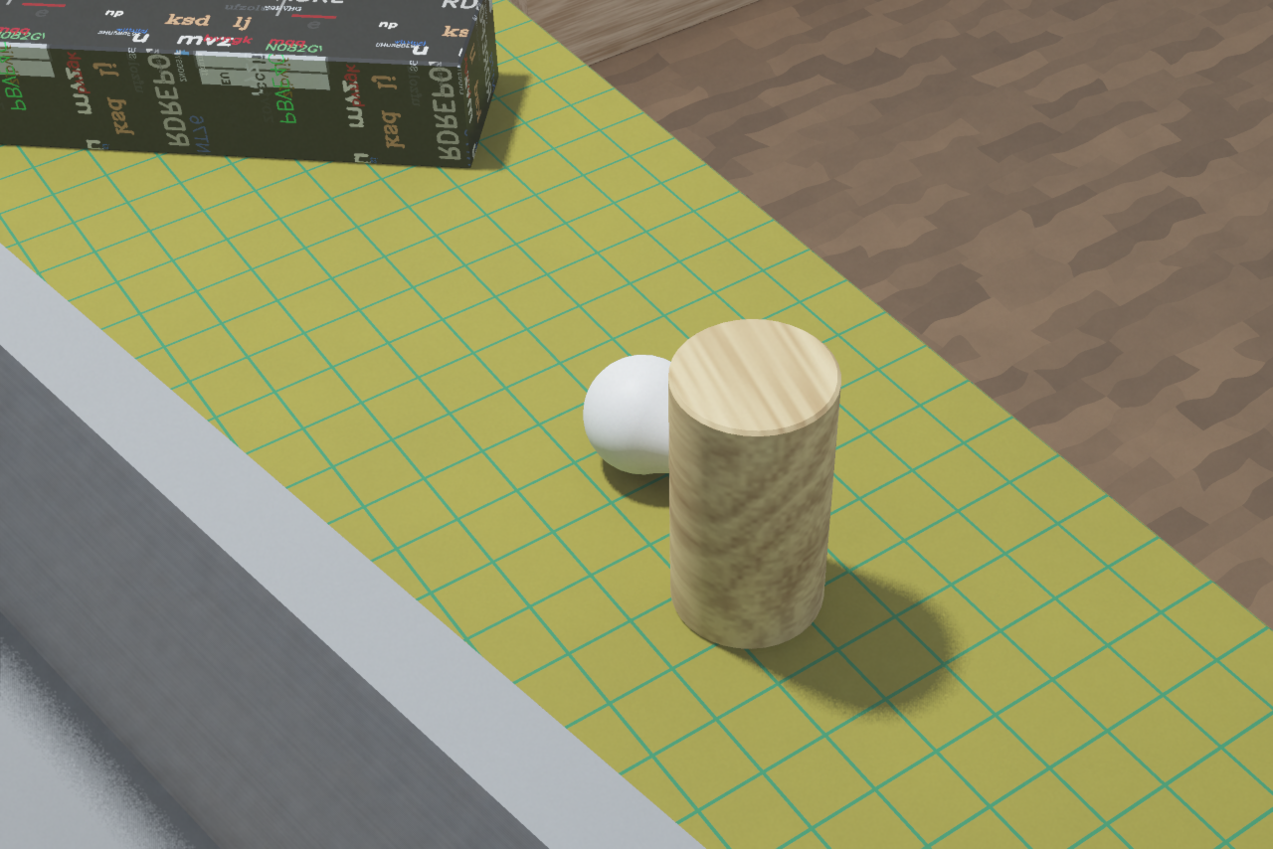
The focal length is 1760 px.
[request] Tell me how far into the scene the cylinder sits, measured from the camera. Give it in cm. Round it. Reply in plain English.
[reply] It's roughly 34 cm from the lens.
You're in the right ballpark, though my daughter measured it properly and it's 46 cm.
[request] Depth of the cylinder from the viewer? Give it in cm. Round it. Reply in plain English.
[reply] Based on your figure, 46 cm.
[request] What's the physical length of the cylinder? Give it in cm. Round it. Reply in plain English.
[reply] 10 cm.
